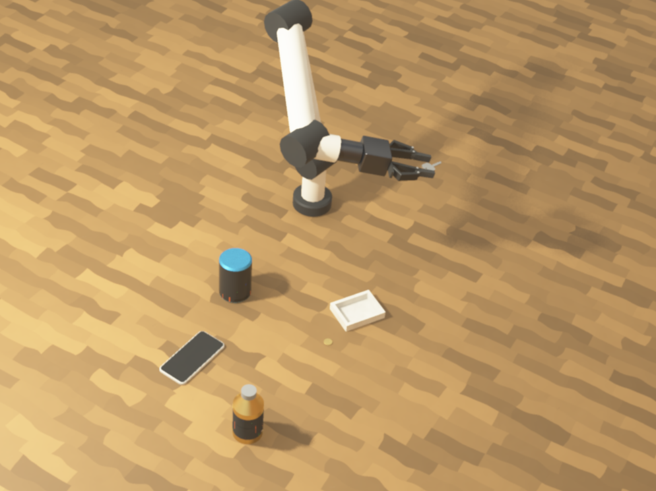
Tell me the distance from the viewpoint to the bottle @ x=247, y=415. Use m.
2.13 meters
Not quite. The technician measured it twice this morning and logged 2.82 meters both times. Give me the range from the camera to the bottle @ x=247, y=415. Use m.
2.82 meters
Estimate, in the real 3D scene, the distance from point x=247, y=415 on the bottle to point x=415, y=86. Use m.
1.79 meters
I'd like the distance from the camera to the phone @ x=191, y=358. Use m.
3.09 meters
